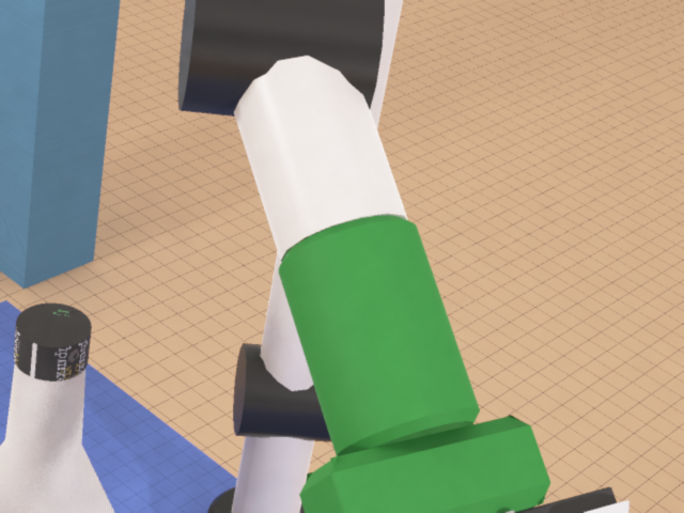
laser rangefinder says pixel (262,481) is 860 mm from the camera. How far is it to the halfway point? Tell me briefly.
That comes to 430 mm.
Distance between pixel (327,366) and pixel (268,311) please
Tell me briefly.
Straight line: 394 mm.
